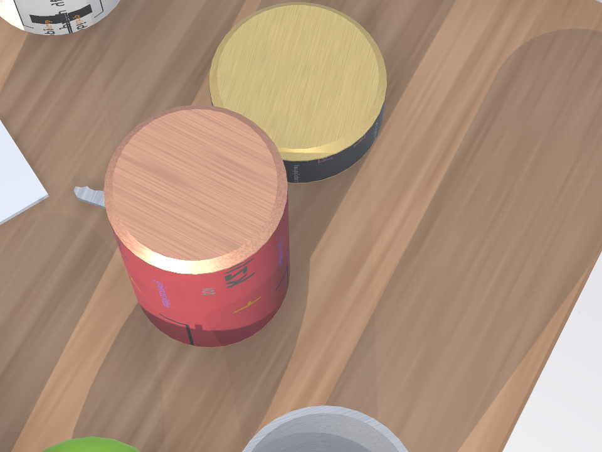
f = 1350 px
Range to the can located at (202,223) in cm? The depth is 53.3 centimeters.
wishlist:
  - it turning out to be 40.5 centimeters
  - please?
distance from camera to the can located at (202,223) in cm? That's 53.3 centimeters.
